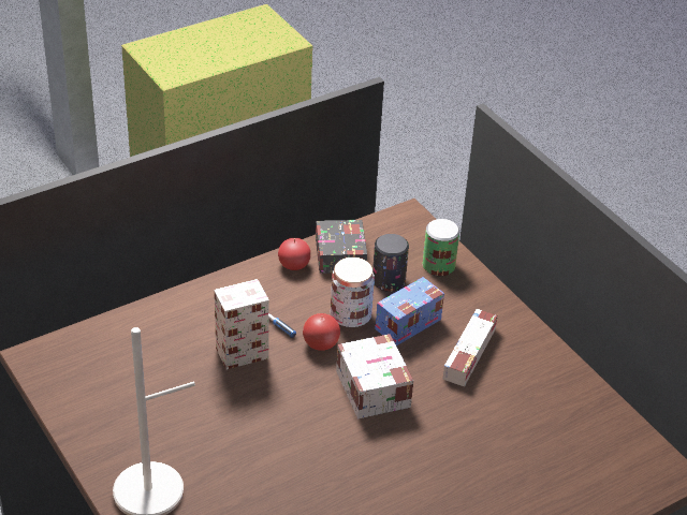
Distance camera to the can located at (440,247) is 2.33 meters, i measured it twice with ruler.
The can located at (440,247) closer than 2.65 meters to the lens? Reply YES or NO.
YES
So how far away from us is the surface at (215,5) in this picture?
4.4 meters
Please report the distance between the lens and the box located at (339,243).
2.37 meters
